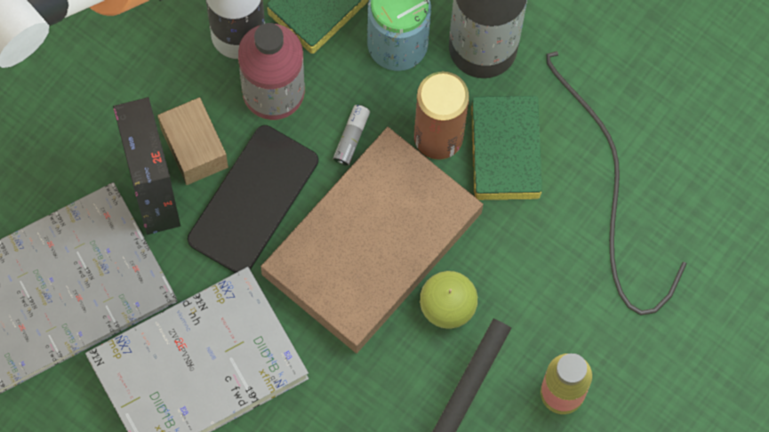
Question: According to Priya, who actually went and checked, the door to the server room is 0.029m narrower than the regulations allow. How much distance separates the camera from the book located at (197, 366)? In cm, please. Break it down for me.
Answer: Actual size ≈ 19.3 cm
Endpoints: (116, 409), (278, 322)
Size in pixels = √((278 − 116)² + (409 − 322)²) = 184 px
Focal length ≈ 2370 px
Distance = focal length × actual size / size in pixels = 2370 × 19.3 / 184 = 248.6 cm
